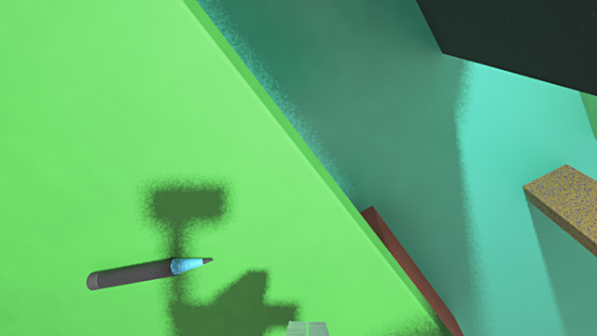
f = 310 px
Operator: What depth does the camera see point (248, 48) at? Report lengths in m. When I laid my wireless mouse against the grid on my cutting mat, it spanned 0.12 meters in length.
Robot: 1.057 meters
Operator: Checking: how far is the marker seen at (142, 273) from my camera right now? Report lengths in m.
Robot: 0.223 meters
